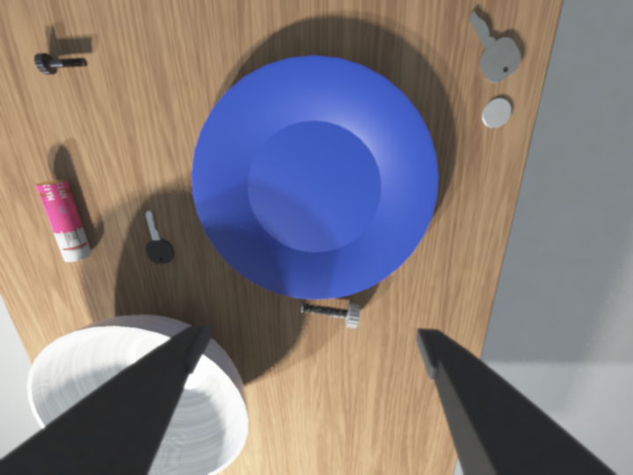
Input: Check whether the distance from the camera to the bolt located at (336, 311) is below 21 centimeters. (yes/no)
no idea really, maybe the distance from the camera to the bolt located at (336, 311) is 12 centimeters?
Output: No
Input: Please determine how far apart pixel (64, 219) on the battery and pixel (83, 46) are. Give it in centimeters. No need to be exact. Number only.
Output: 14
